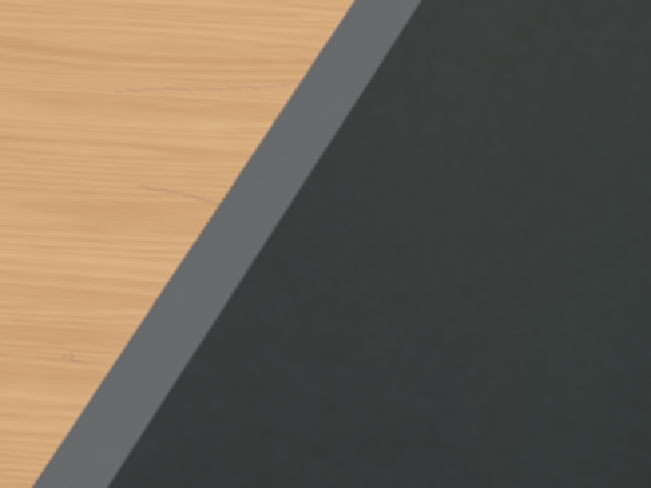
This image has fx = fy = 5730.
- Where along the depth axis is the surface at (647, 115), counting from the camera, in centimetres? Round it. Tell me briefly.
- Approximately 87 centimetres.
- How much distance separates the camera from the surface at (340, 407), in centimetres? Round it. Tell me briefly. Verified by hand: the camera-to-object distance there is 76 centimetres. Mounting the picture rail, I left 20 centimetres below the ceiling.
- Using the given value, 76 centimetres.
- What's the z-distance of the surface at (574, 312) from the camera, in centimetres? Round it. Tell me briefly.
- 85 centimetres from the camera.
